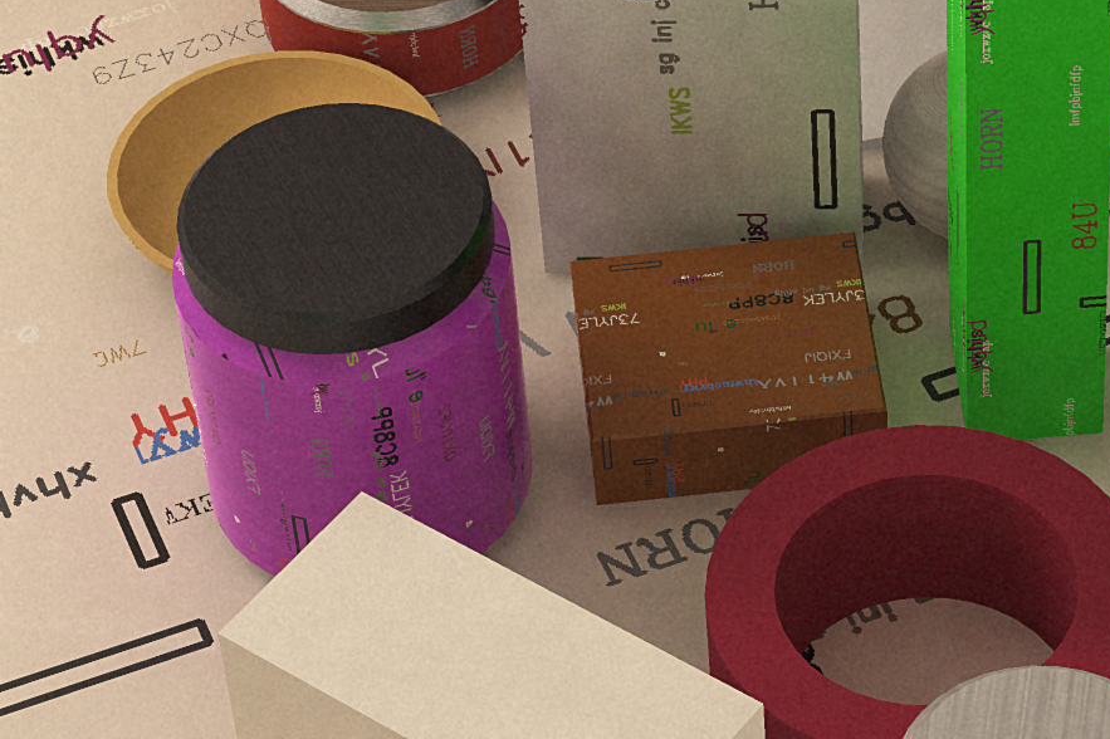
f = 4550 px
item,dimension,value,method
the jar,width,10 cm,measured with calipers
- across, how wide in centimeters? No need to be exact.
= 10
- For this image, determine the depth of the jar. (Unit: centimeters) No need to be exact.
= 133
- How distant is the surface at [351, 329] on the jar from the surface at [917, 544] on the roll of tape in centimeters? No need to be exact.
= 19
